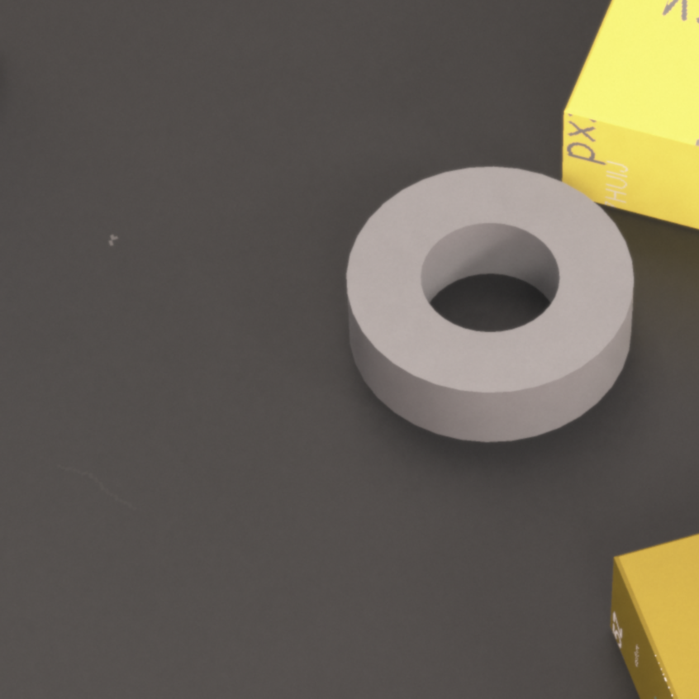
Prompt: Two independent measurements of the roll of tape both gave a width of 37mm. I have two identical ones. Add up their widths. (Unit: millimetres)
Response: 74mm

